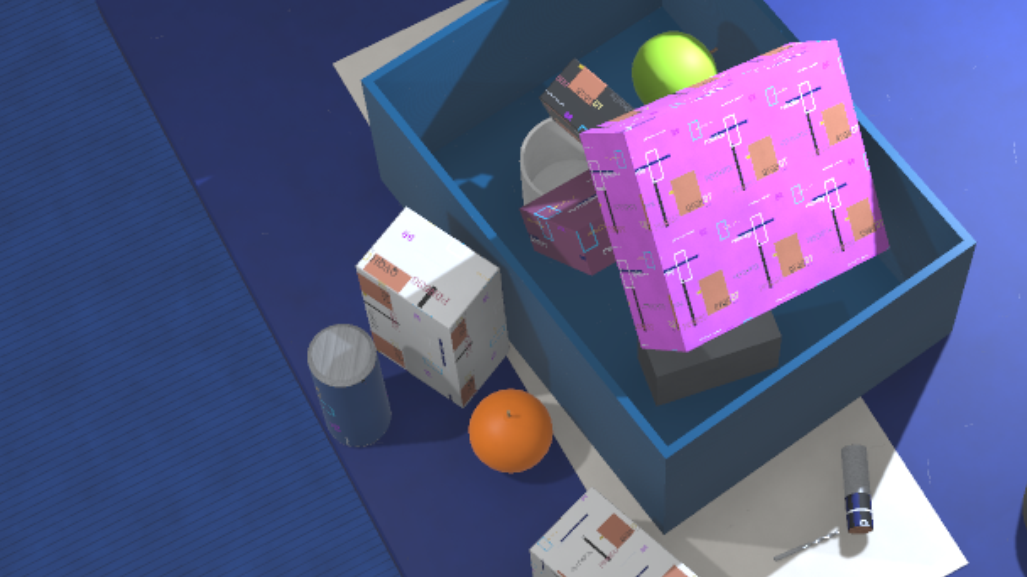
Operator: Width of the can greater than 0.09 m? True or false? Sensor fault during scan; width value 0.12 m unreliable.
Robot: False
